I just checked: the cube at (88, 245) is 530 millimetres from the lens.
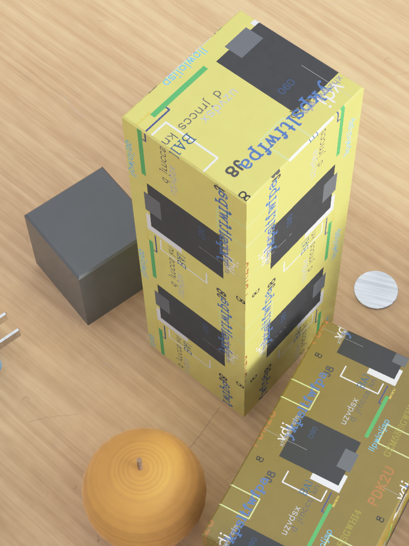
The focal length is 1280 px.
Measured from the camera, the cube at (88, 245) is 530 millimetres away.
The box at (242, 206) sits 400 millimetres from the camera.
